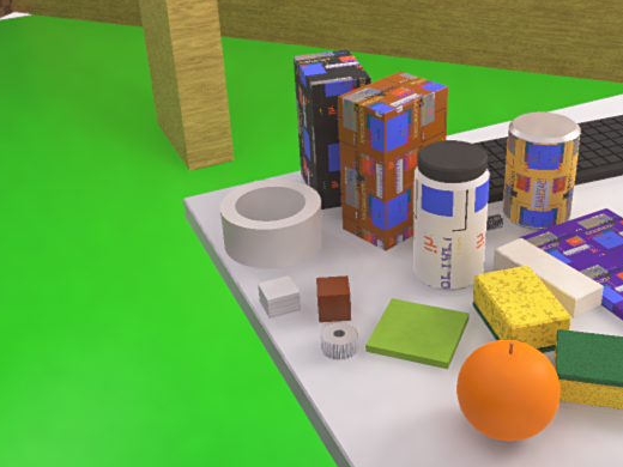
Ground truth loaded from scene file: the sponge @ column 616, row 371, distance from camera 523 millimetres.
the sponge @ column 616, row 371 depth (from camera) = 523 millimetres.
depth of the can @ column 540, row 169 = 676 millimetres.
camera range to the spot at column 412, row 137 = 661 millimetres.
